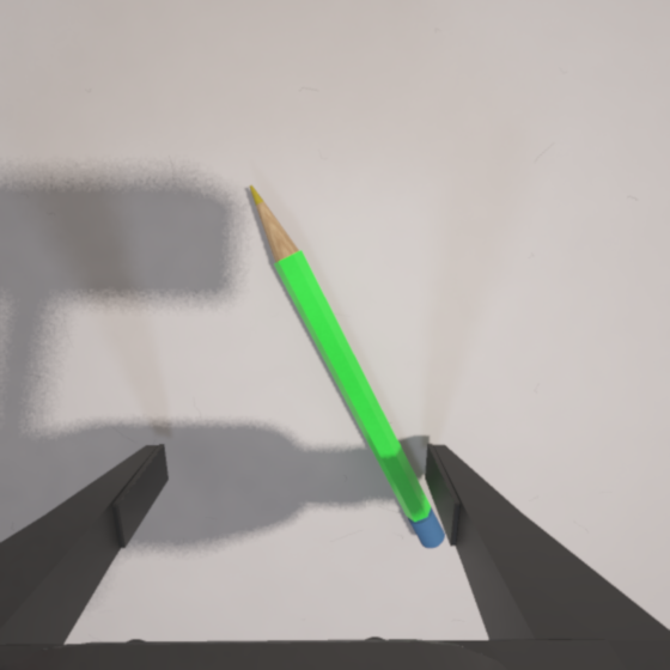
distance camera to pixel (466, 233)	11.6 centimetres
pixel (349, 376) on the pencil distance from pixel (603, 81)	10.6 centimetres
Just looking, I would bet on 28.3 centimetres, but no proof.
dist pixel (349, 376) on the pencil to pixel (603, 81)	10.6 centimetres
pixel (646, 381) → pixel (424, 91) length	11.4 centimetres
